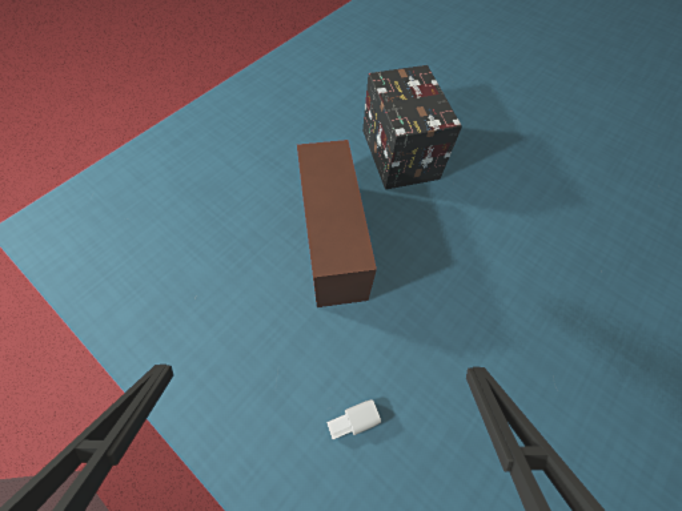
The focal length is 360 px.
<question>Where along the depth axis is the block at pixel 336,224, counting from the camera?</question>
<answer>About 0.27 meters</answer>
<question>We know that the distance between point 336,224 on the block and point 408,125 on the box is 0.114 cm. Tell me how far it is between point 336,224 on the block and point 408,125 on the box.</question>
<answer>That 0.114 cm doesn't fit this picture. I'd estimate 0.114 meters.</answer>
